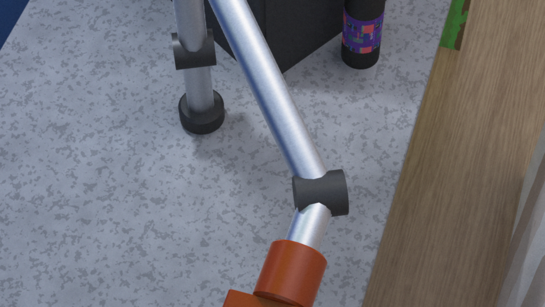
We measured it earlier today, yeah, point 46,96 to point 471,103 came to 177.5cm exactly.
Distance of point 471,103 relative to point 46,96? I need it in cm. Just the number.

177.5

